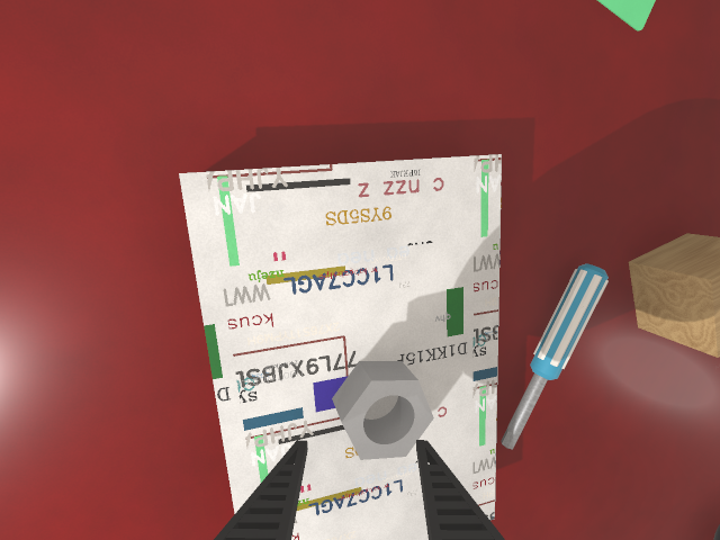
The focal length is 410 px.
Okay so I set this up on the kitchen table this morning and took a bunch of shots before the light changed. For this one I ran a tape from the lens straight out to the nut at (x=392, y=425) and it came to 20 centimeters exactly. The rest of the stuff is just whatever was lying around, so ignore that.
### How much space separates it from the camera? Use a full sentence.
The camera is separated from the nut at (x=392, y=425) by 20 centimeters.

